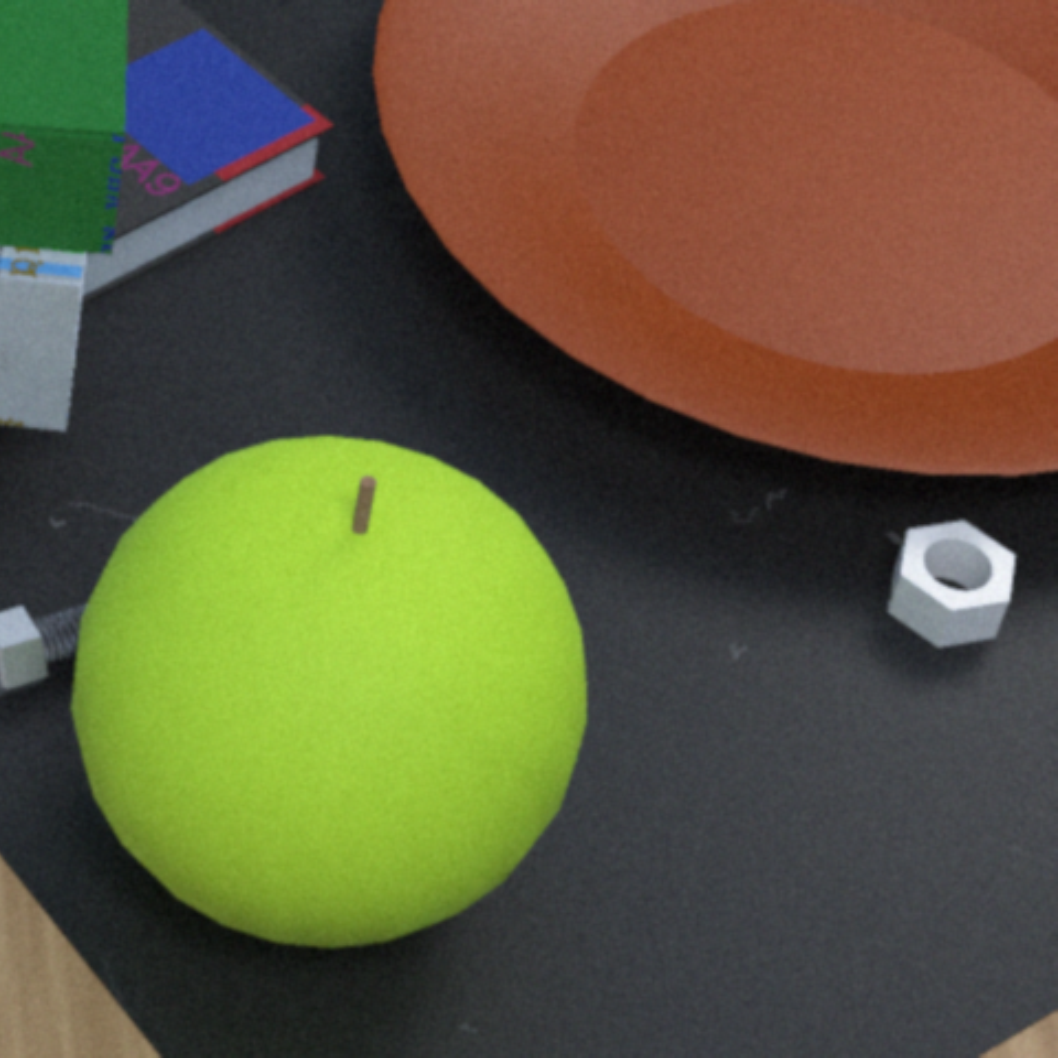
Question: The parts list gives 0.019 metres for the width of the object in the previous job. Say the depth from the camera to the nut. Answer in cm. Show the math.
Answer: True span ≈ 2.0 cm
Edge pixels: (896, 574), (1009, 593)
Span in pixels = √((1009 - 896)² + (593 - 574)²) = 115 px
Focal length ≈ 3770 px
Depth = focal length × true span / span in pixels = 3770 × 2.0 / 115 = 65.6 cm
